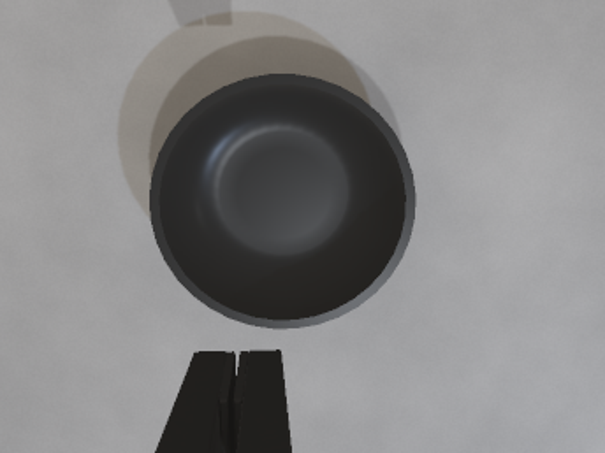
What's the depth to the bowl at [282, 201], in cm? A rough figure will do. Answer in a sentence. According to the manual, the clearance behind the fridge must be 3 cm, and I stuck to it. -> The bowl at [282, 201] sits about 26 cm away.
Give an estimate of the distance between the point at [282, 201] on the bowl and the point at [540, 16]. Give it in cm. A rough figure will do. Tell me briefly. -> Roughly 10 cm in a straight line.
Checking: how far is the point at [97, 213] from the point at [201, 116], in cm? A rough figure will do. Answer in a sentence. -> I'd say 5 cm.
